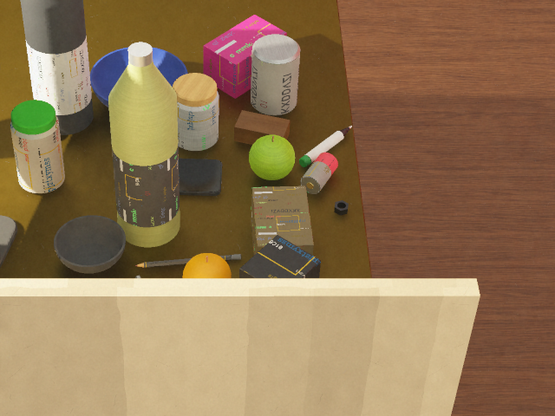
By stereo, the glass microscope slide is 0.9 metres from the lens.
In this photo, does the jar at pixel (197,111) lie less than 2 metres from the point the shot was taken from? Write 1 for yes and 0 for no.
1
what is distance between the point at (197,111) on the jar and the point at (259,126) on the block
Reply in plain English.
approx 0.1 metres
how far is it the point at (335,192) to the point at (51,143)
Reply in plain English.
approx 0.4 metres
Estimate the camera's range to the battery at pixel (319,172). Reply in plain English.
It's 1.7 metres away.
